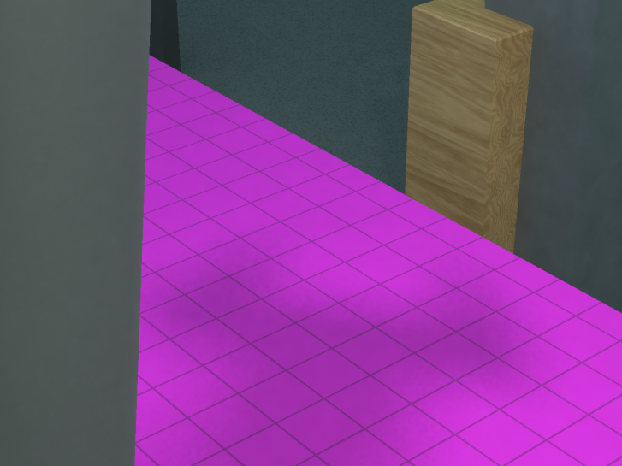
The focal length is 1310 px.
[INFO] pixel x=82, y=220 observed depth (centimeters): 22.5
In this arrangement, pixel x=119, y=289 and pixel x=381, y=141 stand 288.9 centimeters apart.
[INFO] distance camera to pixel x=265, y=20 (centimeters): 379.3
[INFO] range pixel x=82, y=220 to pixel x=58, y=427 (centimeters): 3.9
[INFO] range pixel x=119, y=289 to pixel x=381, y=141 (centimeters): 288.9
